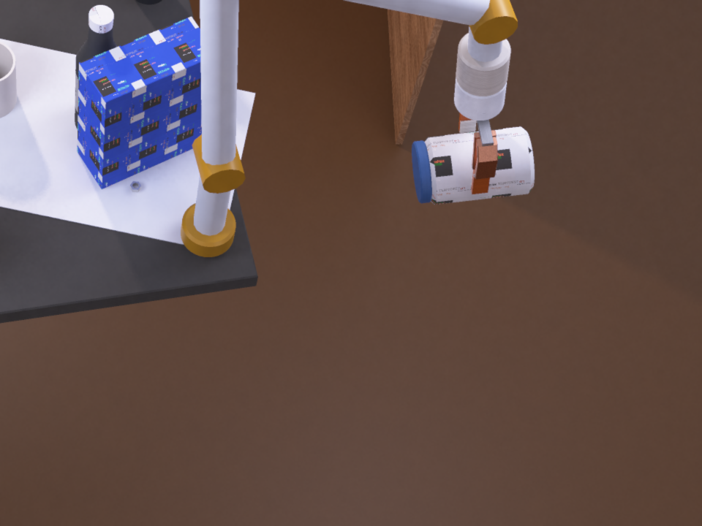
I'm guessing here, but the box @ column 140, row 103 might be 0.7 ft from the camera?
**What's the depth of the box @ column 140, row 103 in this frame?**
Roughly 6.6 ft.

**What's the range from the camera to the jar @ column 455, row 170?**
Roughly 6.9 ft.

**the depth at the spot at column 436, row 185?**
Roughly 6.9 ft.

